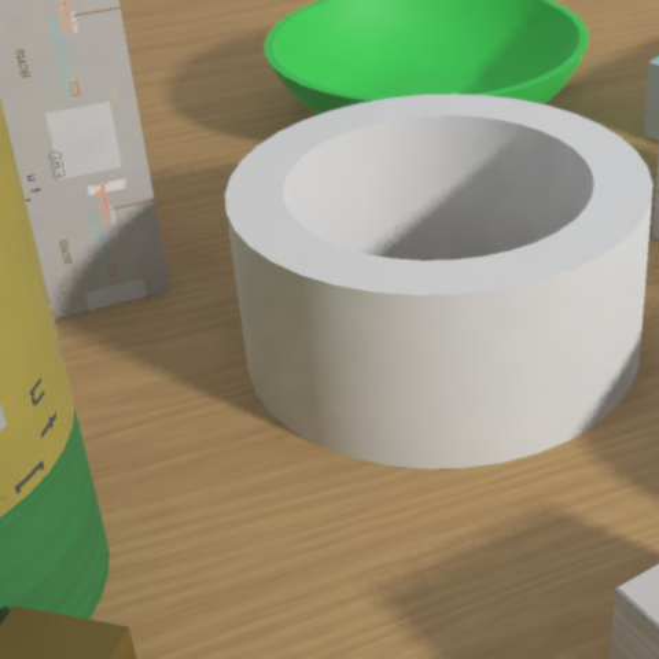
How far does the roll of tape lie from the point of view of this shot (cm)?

26.7

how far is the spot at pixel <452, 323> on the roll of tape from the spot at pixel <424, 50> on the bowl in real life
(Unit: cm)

23.8

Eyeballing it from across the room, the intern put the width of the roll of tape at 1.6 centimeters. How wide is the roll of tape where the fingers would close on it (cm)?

9.7

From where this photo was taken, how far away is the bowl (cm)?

48

